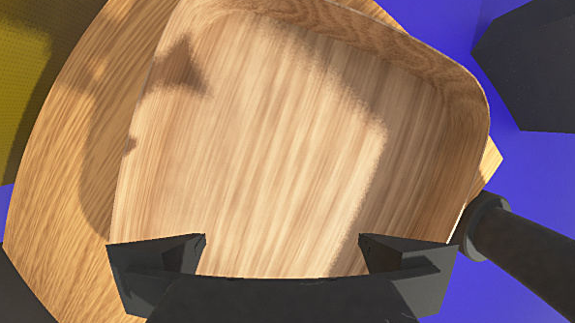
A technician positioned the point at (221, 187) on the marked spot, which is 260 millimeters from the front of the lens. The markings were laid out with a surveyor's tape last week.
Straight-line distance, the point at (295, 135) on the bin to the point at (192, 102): 113 millimeters.
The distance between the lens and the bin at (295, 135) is 253 millimeters.
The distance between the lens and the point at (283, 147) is 255 millimeters.
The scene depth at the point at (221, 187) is 260 millimeters.
